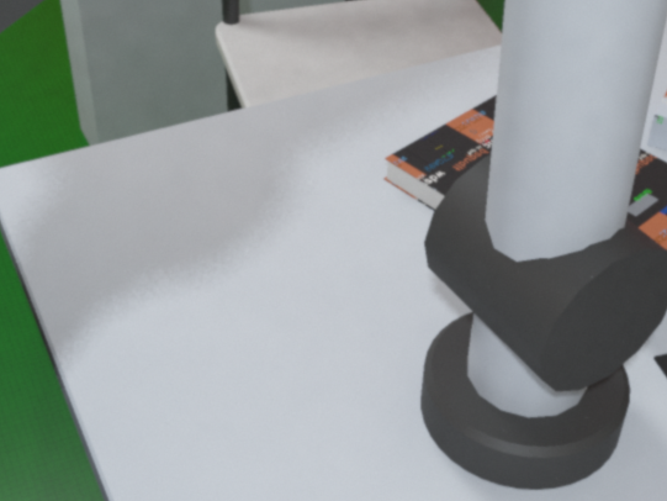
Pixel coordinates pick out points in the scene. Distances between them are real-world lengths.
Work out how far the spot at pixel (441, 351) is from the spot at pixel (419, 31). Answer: approximately 47.3 inches
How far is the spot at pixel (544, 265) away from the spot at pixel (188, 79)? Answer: approximately 68.5 inches
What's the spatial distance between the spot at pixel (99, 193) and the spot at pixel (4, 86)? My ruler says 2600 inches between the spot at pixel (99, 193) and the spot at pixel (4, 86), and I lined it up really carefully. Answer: About 70.5 inches, going by the photo. Is 2600 inches a typo?
